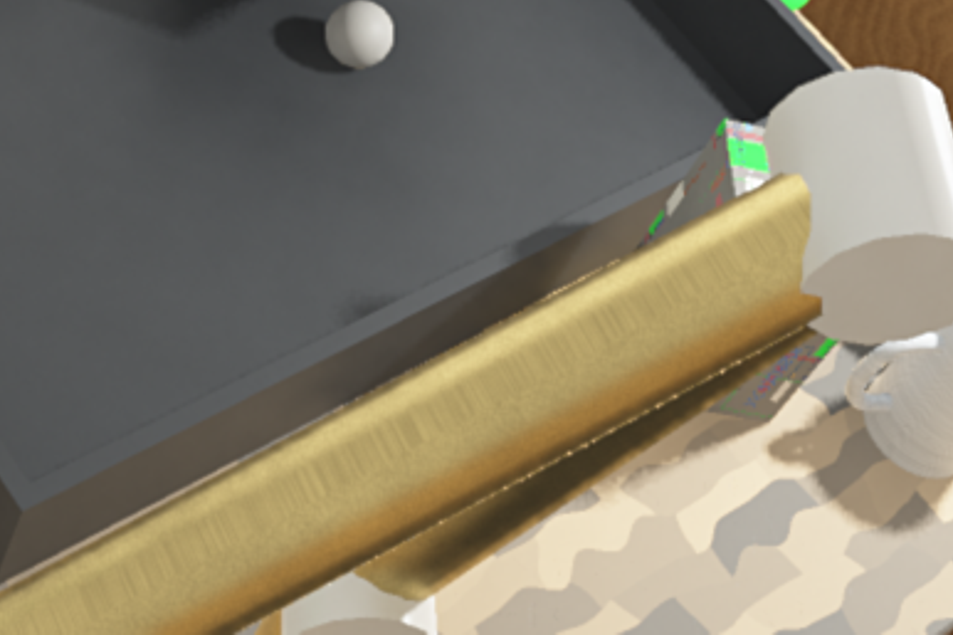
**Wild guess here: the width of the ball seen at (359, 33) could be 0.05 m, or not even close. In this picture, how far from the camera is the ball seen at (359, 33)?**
1.28 m.

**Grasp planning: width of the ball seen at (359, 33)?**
0.04 m.

